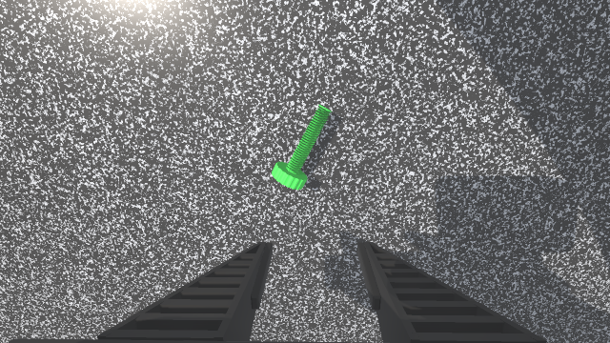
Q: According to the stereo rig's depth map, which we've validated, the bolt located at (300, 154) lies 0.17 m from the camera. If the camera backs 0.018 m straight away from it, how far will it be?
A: 0.188 m
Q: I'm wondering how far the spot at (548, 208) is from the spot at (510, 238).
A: 0.034 m
